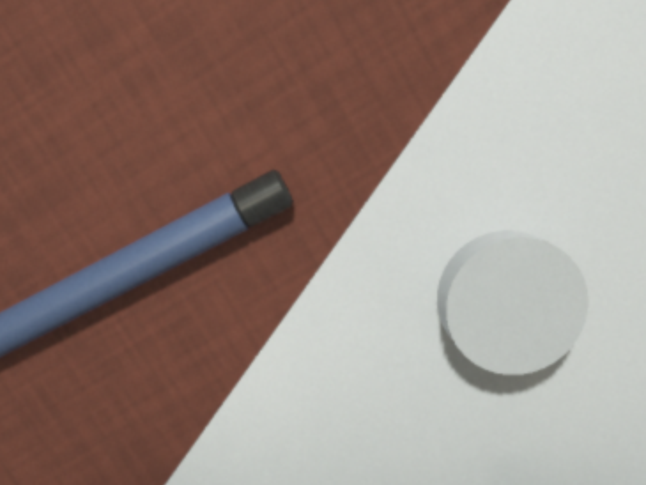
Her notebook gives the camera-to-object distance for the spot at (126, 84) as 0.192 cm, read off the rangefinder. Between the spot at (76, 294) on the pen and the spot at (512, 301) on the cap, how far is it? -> 0.105 metres.
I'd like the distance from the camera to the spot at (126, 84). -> 0.192 cm can't be right. It looks like about 0.192 metres.
